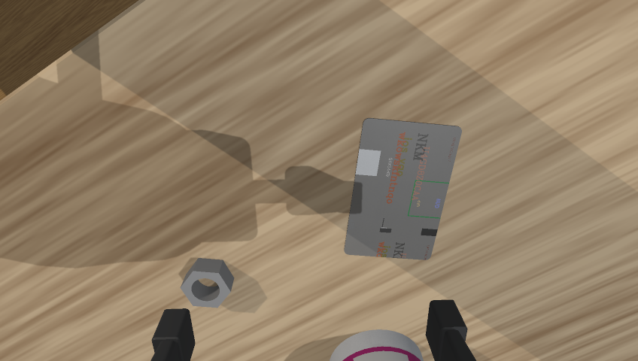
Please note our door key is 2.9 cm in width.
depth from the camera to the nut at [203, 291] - 25.9 cm
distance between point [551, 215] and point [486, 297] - 6.7 cm
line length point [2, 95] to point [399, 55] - 93.6 cm
